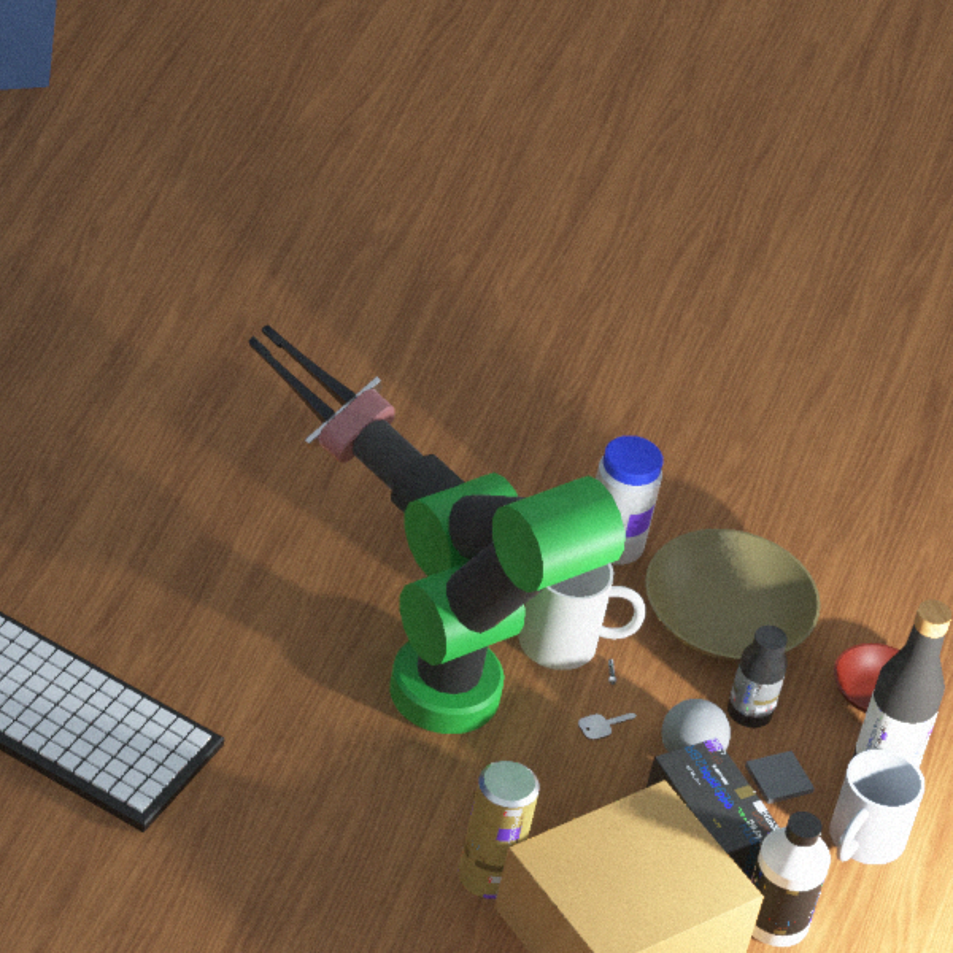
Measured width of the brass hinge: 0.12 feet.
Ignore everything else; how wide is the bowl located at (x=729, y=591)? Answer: 0.5 feet.
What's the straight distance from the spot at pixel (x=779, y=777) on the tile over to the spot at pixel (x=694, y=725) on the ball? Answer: 0.3 feet.
